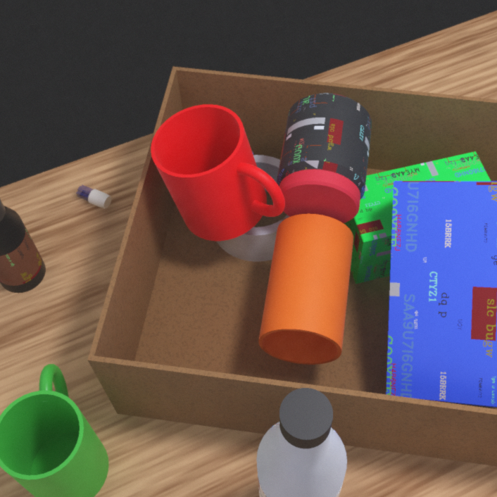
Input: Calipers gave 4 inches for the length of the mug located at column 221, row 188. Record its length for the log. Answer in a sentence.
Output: The span of the mug located at column 221, row 188 along its longest direction is 4 inches.
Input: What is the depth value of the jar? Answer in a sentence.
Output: The jar has a depth from the camera of 21 inches.
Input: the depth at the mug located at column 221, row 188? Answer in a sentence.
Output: The mug located at column 221, row 188 sits 21 inches from the camera.
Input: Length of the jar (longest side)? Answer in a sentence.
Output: The longest visible dimension of the jar is 4 inches.
